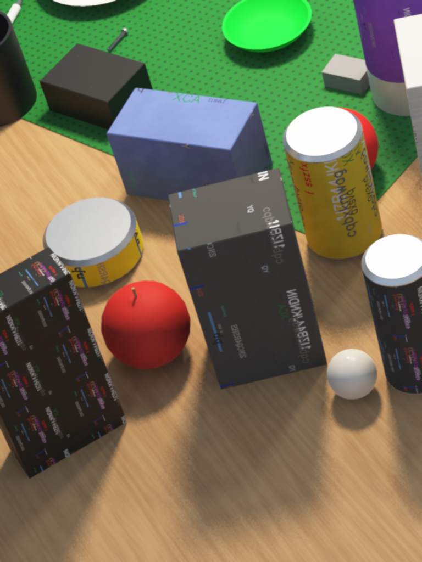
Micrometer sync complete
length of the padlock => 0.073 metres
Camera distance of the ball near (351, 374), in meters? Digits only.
1.43

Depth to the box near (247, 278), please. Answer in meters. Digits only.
1.41

